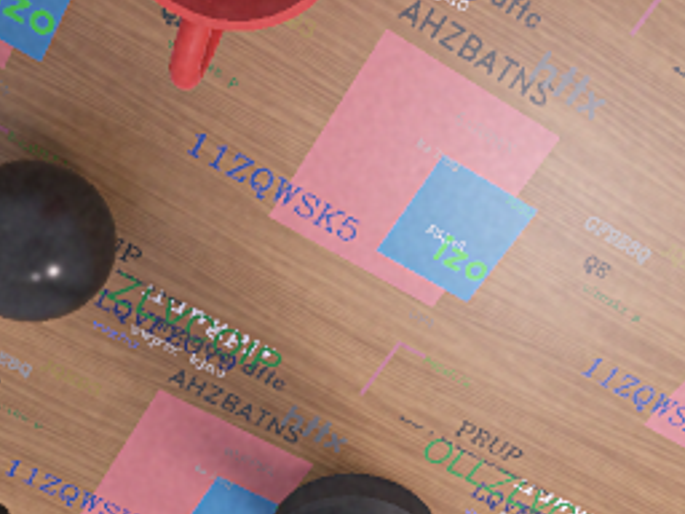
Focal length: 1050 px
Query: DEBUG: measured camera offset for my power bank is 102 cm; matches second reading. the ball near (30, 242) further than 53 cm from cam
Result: No
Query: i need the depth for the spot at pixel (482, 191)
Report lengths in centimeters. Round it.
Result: 45 cm
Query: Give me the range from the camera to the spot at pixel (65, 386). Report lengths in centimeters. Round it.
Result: 51 cm
